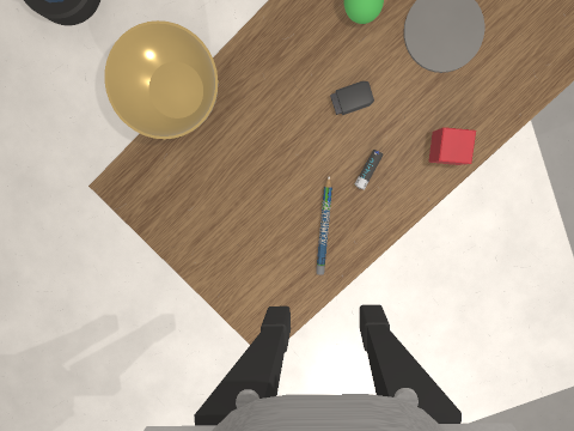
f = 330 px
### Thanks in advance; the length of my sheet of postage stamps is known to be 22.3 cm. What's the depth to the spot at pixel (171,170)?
Around 43.7 cm.

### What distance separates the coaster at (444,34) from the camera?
Around 37.9 cm.

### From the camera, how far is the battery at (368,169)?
Around 39.7 cm.

